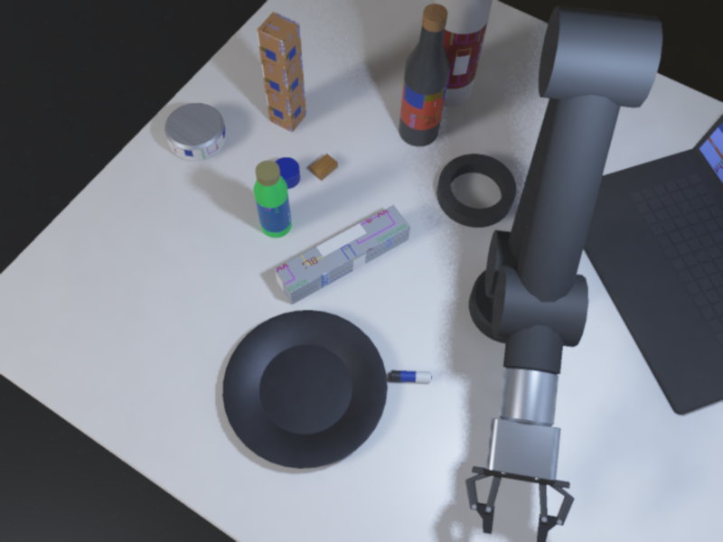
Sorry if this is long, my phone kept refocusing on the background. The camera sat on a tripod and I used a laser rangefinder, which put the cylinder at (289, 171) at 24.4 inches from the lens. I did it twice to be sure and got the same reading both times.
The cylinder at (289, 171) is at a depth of 24.4 inches.
